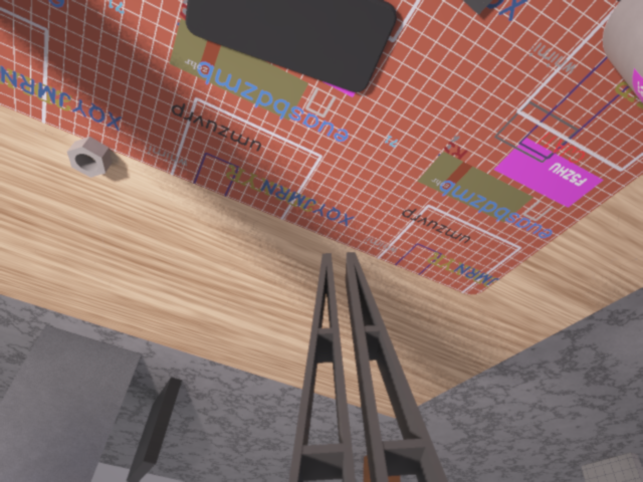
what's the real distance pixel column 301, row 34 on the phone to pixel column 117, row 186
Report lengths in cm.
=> 26 centimetres.
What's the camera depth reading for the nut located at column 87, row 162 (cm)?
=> 44.1 centimetres.
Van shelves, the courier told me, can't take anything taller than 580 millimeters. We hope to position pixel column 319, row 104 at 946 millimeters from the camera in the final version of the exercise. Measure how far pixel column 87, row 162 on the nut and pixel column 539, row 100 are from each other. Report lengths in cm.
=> 41.3 centimetres.
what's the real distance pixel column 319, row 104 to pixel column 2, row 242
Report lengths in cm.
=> 44.4 centimetres.
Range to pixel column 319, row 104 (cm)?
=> 38.2 centimetres.
